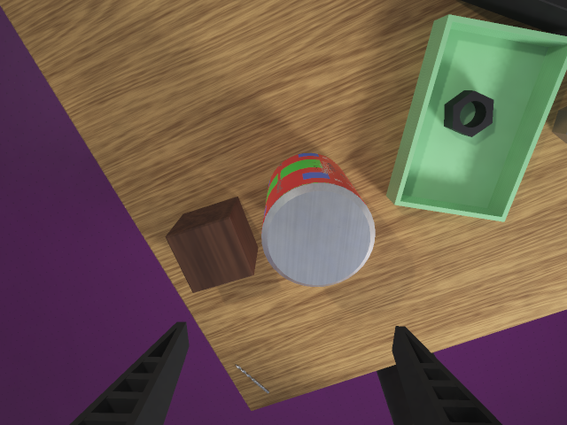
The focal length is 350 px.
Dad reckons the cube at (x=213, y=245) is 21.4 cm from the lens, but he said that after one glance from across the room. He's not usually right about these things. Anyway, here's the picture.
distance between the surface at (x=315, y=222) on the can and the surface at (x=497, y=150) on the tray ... 20.3 cm.
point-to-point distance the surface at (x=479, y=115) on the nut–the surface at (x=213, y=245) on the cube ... 24.6 cm.
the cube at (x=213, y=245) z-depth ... 28.3 cm.
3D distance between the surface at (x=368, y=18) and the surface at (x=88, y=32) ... 22.5 cm.
